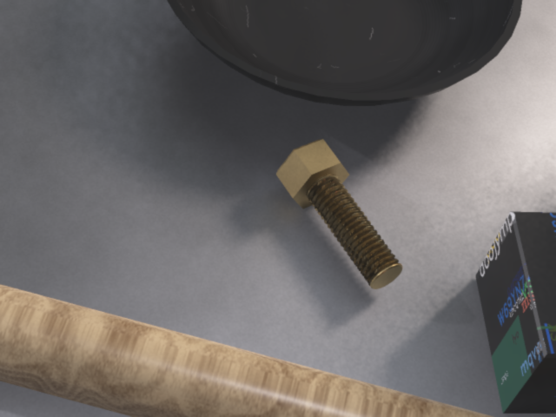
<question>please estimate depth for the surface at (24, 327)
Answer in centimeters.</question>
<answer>I'd say 27 cm.</answer>
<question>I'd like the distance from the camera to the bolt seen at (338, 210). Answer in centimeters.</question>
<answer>Maybe 31.9 cm.</answer>
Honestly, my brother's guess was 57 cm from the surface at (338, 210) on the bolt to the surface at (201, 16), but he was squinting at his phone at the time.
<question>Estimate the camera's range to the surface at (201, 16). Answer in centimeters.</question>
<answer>Approximately 36 cm.</answer>
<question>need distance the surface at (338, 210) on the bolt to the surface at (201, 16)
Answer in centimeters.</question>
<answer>Looks like 9.1 cm.</answer>
